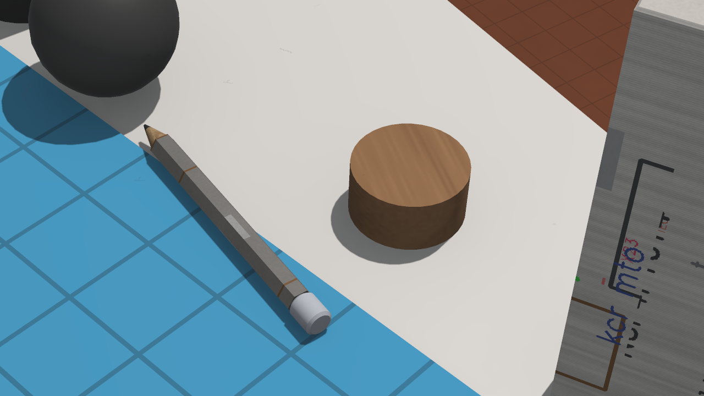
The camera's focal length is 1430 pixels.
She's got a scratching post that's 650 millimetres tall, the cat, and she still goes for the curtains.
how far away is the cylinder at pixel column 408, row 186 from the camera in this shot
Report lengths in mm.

~499 millimetres

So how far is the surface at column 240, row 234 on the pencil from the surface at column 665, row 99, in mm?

~196 millimetres

